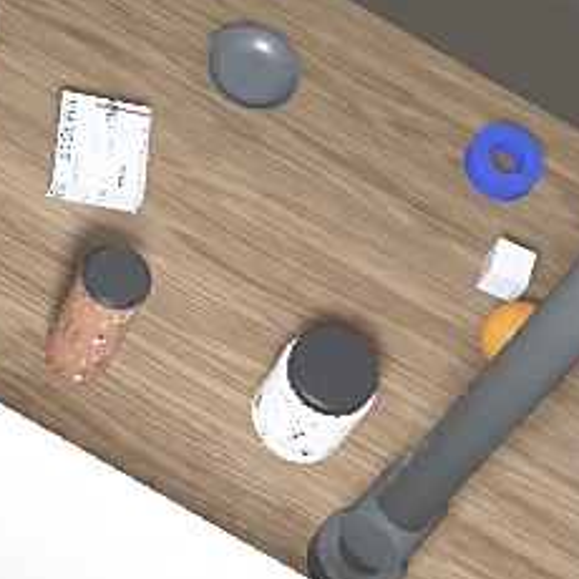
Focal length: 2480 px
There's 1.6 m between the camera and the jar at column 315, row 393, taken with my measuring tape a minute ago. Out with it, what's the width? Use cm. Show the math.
Depth = 160.0 cm, as given
Opposite edges: (275, 364), (357, 422)
Apparent size = √((357 − 275)² + (422 − 364)²) = 100 px
True size = depth × apparent size ÷ focal length = 160.0 × 100 ÷ 2480 = 6.5 cm
